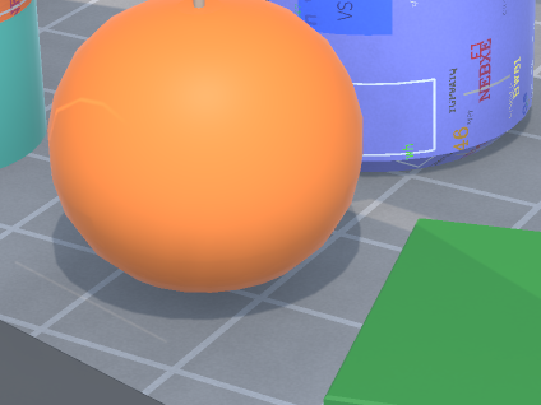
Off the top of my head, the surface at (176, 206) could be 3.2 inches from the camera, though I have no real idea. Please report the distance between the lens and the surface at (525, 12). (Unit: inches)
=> 21.6 inches.
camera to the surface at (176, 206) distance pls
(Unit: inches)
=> 18.1 inches.
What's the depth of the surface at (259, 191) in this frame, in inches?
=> 18.1 inches.
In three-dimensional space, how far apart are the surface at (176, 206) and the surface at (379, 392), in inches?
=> 5.2 inches.
